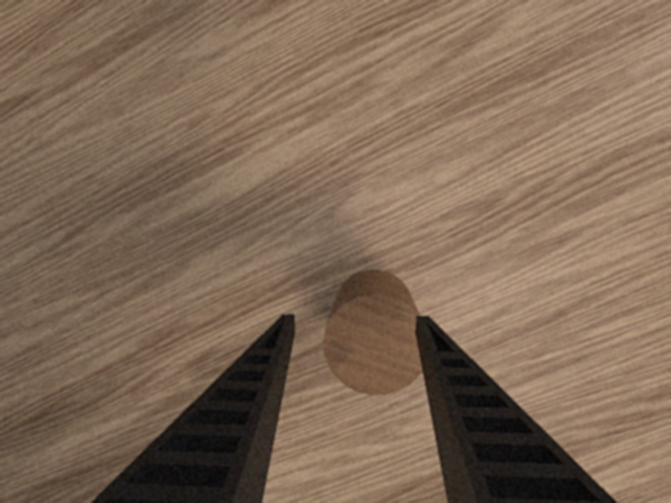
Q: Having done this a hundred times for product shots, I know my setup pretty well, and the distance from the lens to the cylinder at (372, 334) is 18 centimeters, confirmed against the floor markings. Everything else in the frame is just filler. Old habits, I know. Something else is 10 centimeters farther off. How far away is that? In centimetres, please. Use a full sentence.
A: It works out to 28 centimeters.
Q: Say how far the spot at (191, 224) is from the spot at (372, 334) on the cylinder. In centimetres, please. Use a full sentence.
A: The spot at (372, 334) on the cylinder and the spot at (191, 224) are 14.4 centimeters apart.
